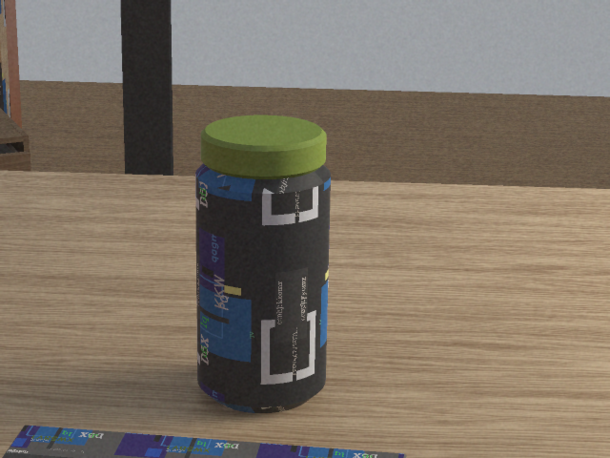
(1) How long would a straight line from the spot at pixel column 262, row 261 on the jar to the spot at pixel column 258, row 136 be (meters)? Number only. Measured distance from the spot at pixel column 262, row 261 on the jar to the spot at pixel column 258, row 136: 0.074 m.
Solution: 0.074
